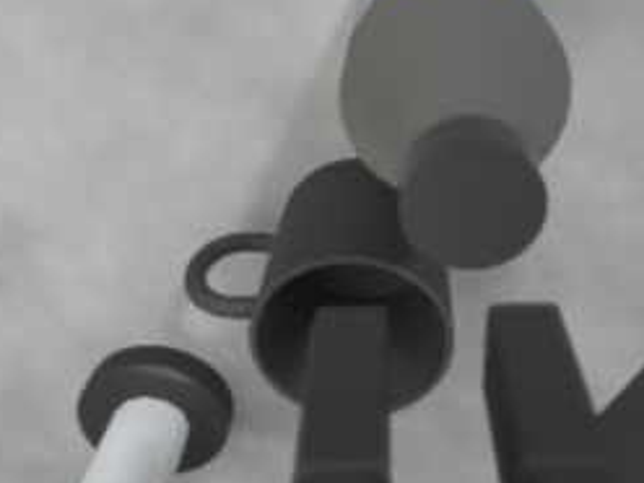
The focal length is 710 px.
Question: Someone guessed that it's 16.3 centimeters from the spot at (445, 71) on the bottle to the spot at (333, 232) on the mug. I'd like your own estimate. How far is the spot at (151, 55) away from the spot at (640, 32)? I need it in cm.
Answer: 23 centimeters

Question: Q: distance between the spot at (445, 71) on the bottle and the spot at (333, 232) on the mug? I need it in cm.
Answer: 14.7 centimeters

